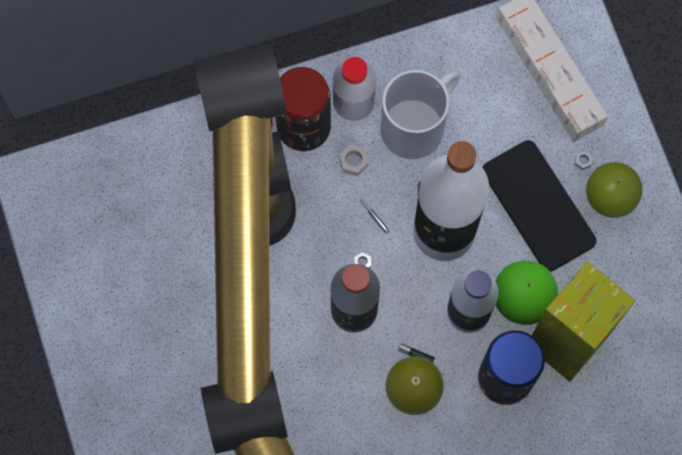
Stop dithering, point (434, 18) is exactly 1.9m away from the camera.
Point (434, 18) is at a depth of 1.9m.
